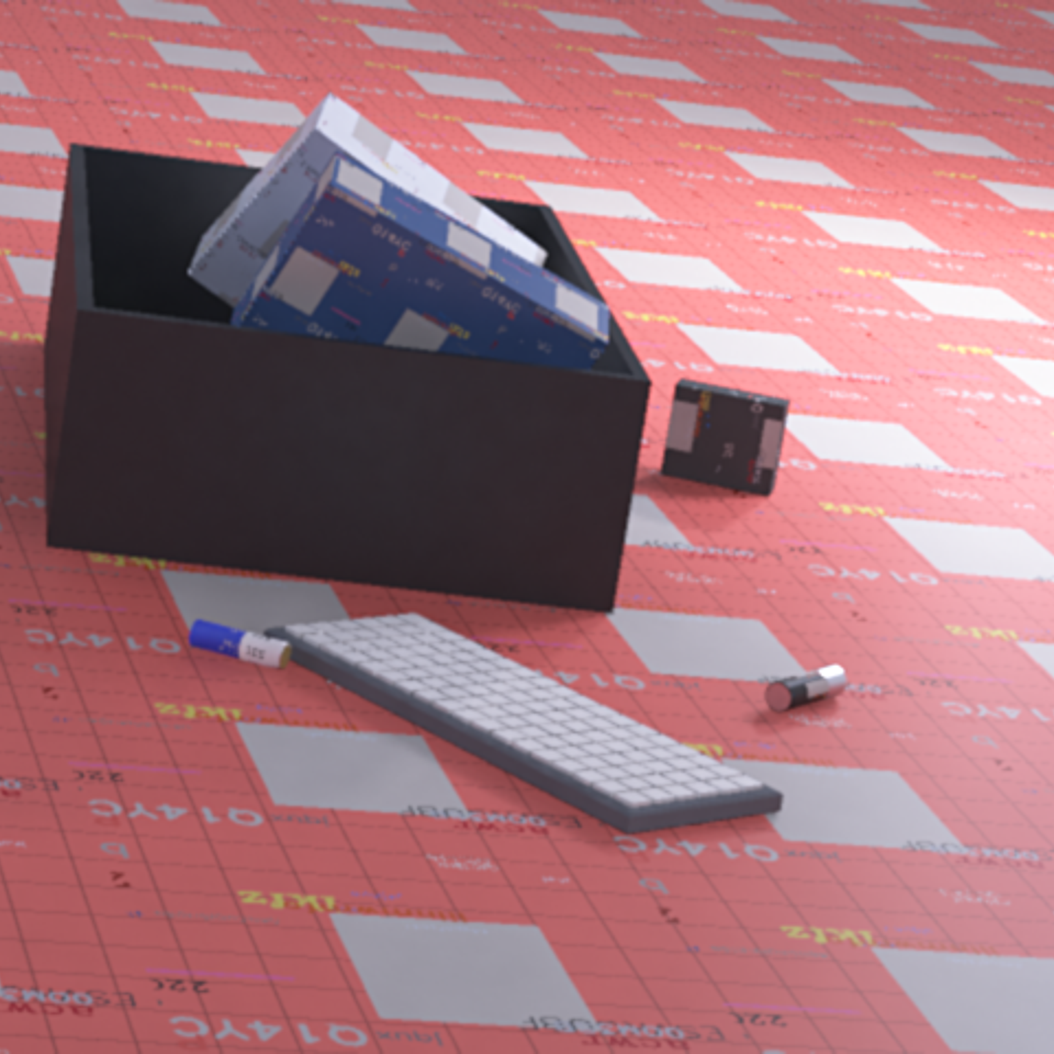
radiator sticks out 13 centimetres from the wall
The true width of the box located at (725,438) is 9 centimetres.
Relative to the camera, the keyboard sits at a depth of 264 centimetres.
